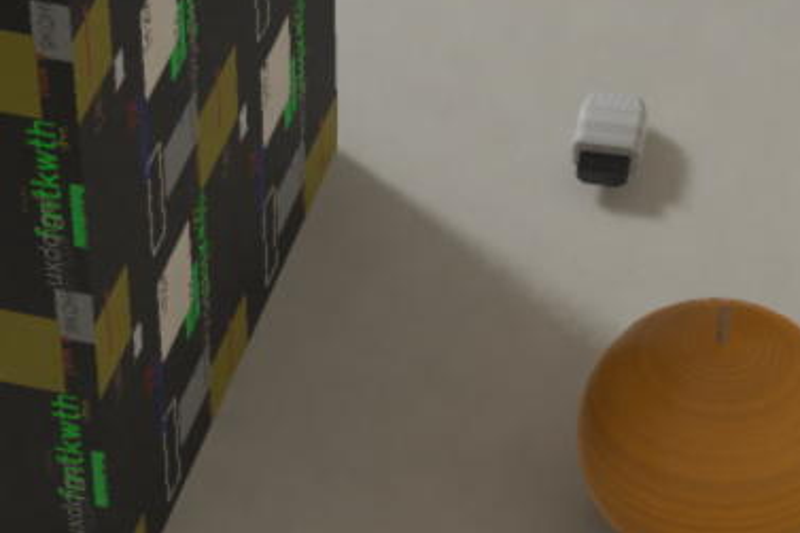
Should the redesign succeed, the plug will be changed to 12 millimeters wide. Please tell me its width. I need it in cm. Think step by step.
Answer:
Depth ≈ 109.8 cm
Edge pixels: (576, 135), (644, 144)
Apparent size = √((644 - 576)² + (144 - 135)²) = 69 px
Focal length ≈ 3990 px
True size = depth × apparent size / focal length = 109.8 × 69 / 3990 = 1.9 cm
